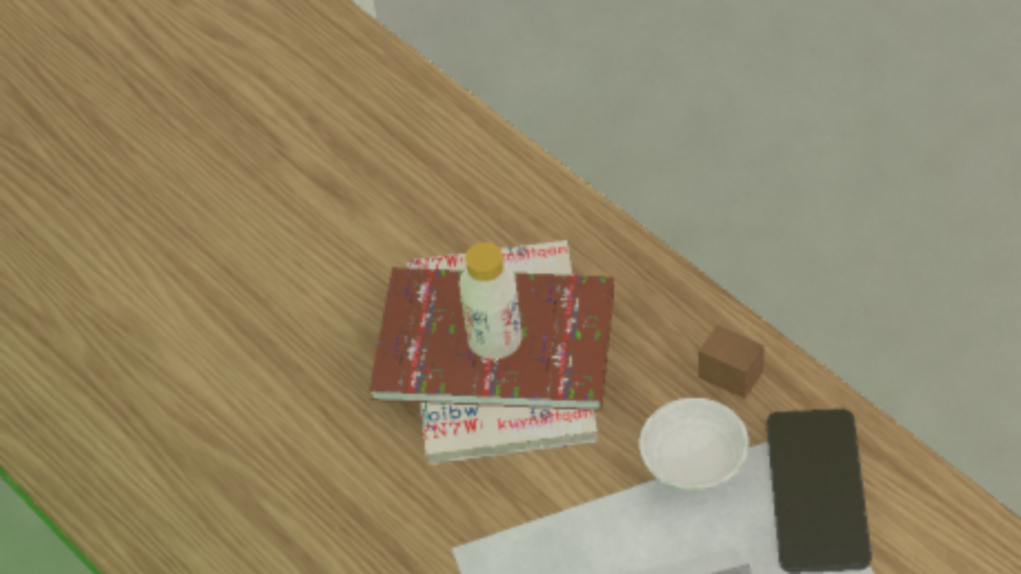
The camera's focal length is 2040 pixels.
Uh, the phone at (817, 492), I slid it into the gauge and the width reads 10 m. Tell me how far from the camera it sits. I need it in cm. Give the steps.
10 m can't be right, so I'll go by the picture.
Physical span ≈ 7.2 cm
Edge pixels: (772, 495), (861, 486)
Span in pixels = √((861 − 772)² + (495 − 486)²) = 89 px
Distance = focal length × physical span / span in pixels = 2040 × 7.2 / 89 = 165.0 cm
